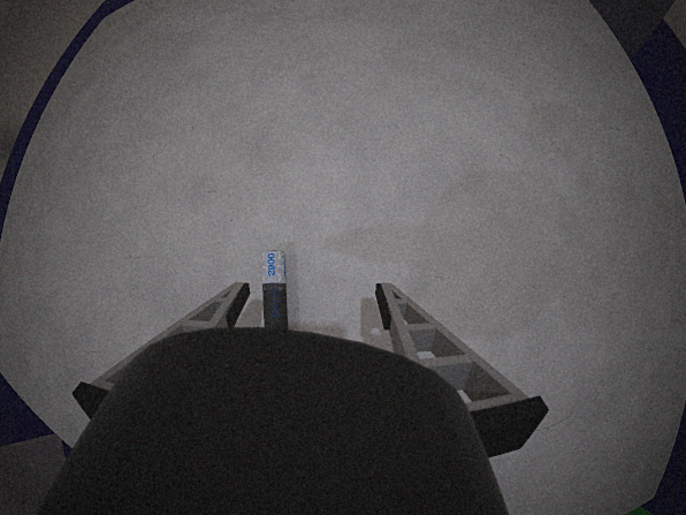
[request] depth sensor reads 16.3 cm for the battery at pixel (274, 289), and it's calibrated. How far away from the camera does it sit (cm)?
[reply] 16.3 cm
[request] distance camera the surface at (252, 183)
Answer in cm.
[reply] 19.2 cm
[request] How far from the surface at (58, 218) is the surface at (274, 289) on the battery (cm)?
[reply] 30.6 cm
